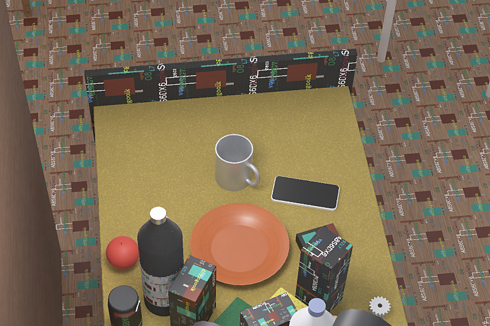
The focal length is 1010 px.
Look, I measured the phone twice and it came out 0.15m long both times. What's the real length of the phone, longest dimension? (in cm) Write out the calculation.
Physical size ≈ 15.0 cm (your figure)
Answer: 15.0 cm
